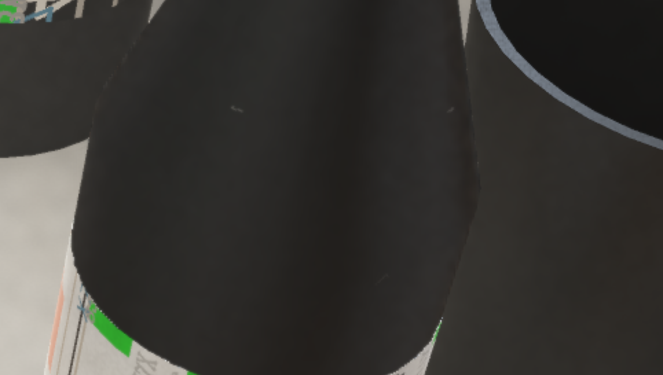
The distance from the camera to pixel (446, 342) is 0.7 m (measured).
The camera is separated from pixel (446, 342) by 0.7 m.
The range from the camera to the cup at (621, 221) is 0.63 m.
